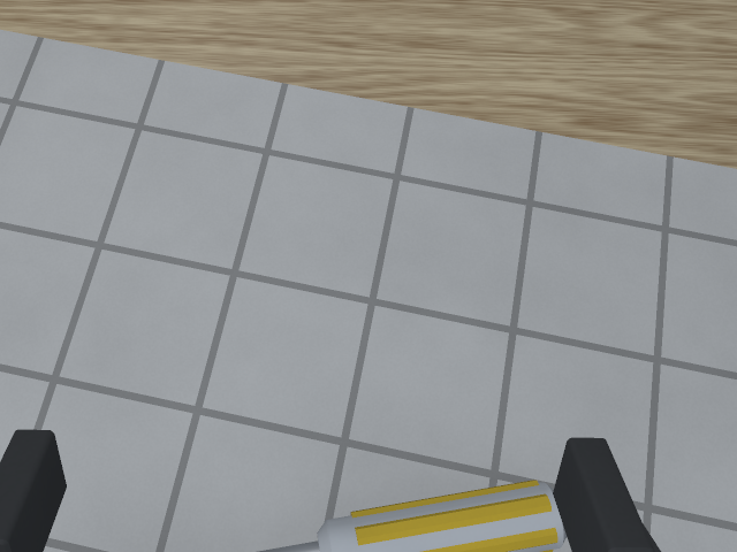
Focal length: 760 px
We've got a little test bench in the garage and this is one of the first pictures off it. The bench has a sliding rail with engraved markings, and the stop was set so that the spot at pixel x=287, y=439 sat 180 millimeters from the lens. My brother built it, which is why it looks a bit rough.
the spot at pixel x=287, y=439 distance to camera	180 millimeters
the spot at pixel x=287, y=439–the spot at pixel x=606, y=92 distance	134 millimeters
